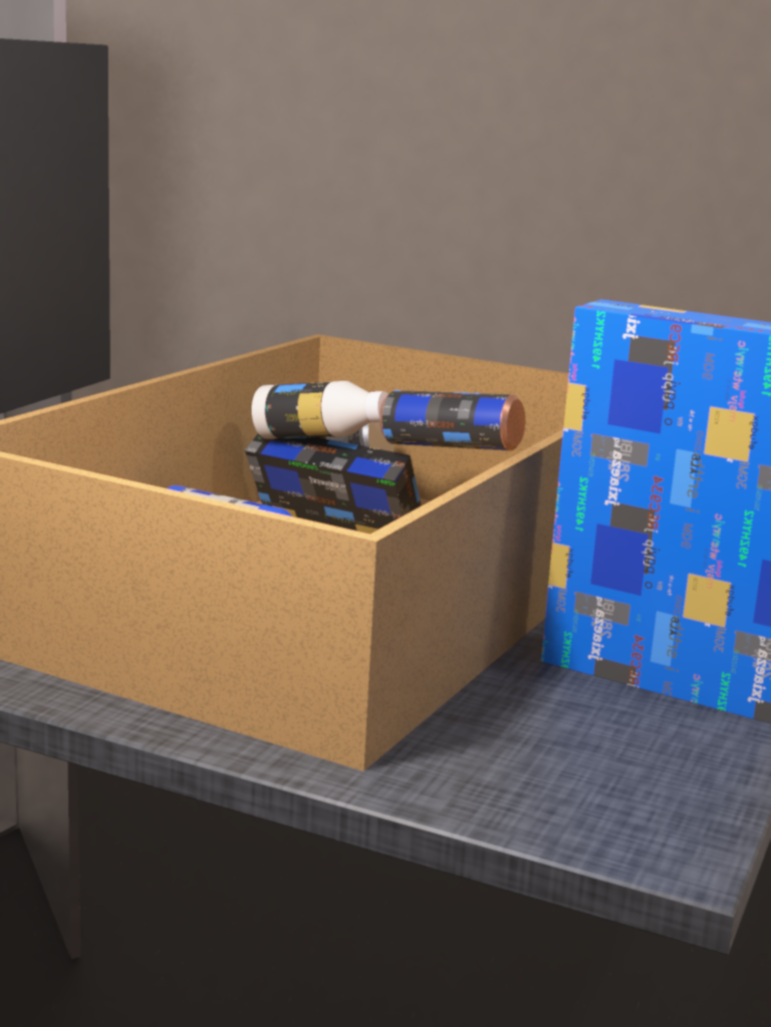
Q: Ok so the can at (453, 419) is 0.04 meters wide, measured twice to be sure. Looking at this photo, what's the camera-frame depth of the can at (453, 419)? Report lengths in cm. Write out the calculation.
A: Physical size ≈ 4.0 cm (as stated)
Edges: (451, 446), (453, 392)
Apparent size = √((453 - 451)² + (446 - 392)²) = 54 px
Focal length ≈ 1390 px
Distance from the camera = focal length · physical size / apparent size = 1390 · 4.0 / 54 = 103.0 cm
